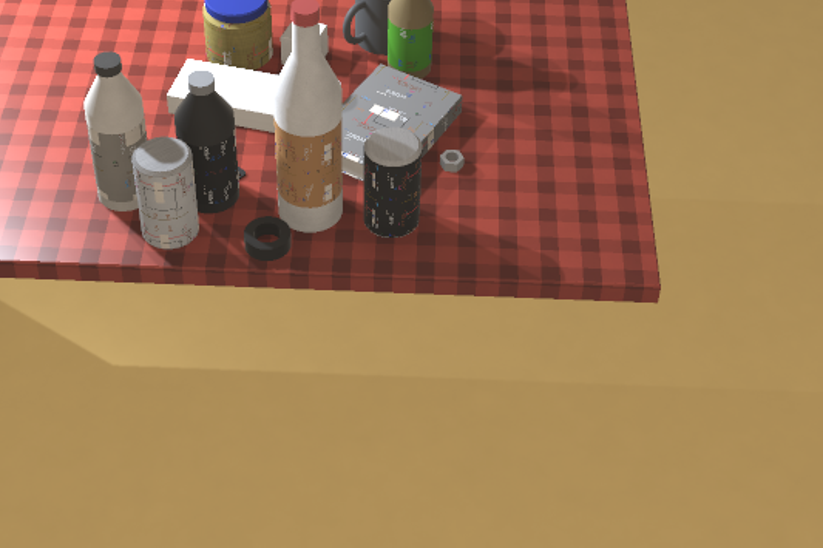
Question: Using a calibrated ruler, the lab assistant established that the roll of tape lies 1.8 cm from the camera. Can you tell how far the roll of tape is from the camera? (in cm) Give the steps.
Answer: 1.8 cm can't be right, so I'll go by the picture.
Real size ≈ 5.3 cm
Edge pixels: (244, 238), (291, 238)
Apparent size = 291 - 244 = 47 px
Focal length ≈ 1530 px
Depth = focal length * real size / apparent size = 1530 * 5.3 / 47 = 172.5 cm
